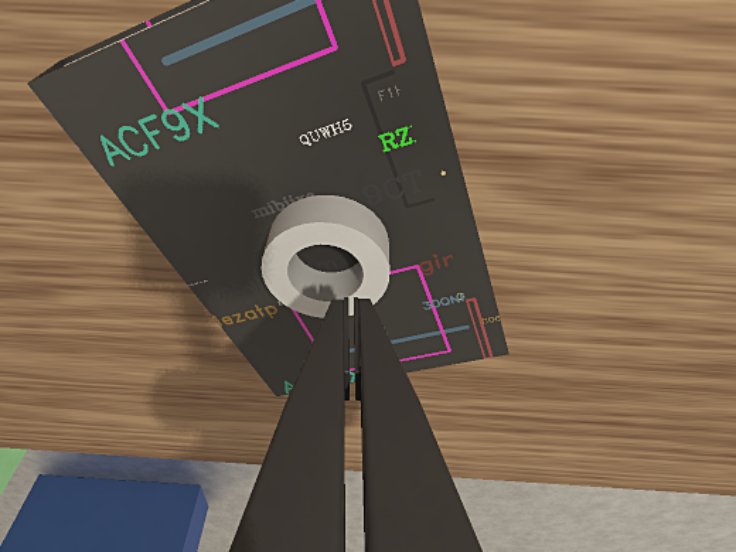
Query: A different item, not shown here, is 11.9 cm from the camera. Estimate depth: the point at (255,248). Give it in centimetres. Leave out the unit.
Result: 21.9
